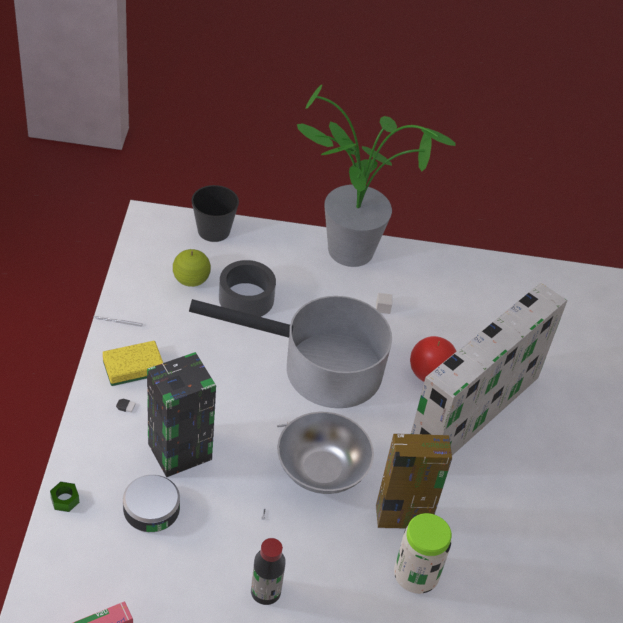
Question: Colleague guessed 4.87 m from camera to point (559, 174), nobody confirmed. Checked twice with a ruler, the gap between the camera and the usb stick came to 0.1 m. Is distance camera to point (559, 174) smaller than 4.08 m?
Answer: Yep

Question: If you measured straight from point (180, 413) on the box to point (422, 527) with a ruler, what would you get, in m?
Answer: About 0.38 m

